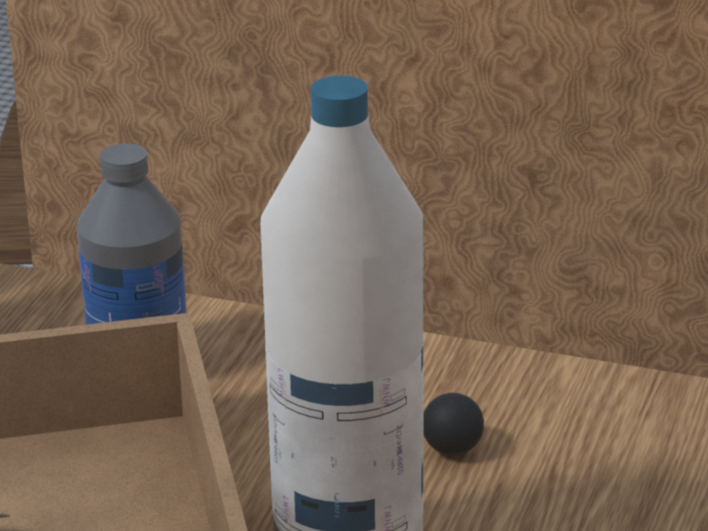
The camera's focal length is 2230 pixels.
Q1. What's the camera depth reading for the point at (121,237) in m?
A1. 1.43m

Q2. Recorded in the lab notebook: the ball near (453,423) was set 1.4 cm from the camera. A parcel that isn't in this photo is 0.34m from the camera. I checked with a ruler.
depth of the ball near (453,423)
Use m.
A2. That 1.4 cm doesn't fit this picture. I'd estimate 1.39m.

